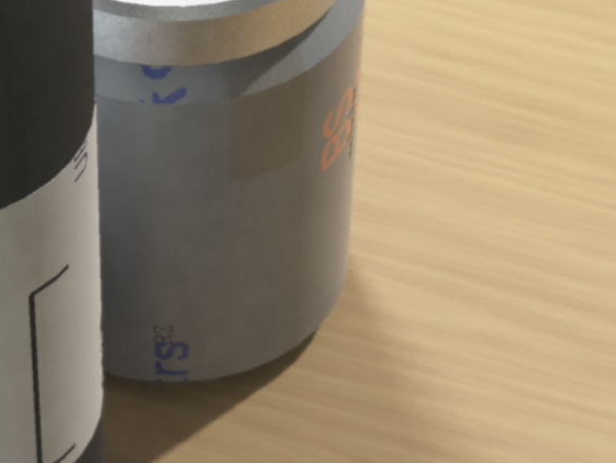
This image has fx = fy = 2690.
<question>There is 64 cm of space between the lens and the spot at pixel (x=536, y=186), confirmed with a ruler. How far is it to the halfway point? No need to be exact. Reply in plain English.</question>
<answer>That would be 32 cm.</answer>
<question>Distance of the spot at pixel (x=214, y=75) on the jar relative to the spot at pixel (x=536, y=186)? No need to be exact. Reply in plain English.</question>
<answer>It comes to 14 cm.</answer>
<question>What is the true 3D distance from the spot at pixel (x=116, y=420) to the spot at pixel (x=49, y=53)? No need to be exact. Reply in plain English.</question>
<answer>Straight line: 15 cm.</answer>
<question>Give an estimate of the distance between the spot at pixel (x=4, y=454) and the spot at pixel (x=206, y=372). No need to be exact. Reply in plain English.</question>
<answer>I get 9 cm.</answer>
